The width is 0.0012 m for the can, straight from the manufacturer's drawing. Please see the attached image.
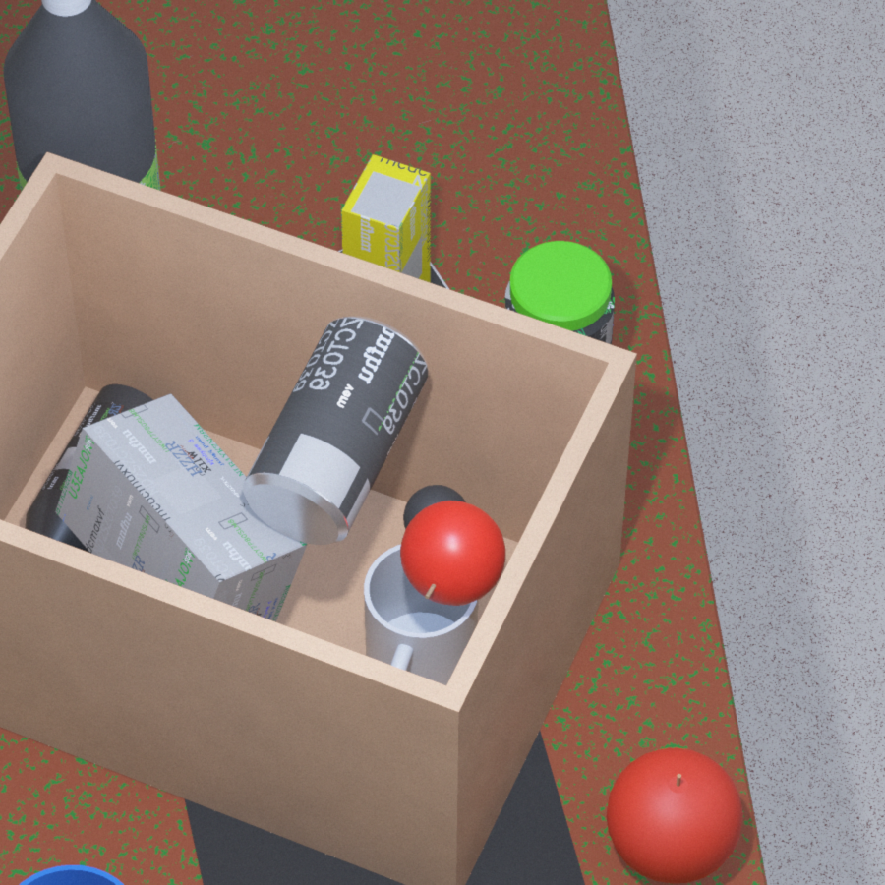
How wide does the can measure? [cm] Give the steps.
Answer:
0.0012 m can't be right, so I'll go by the picture.
Depth ≈ 197.6 cm
Edge pixels: (285, 403), (387, 456)
Size in pixels = √((387 - 285)² + (456 - 403)²) = 115 px
Focal length ≈ 3460 px
Actual size = depth · size in pixels / focal length = 197.6 · 115 / 3460 = 6.6 cm
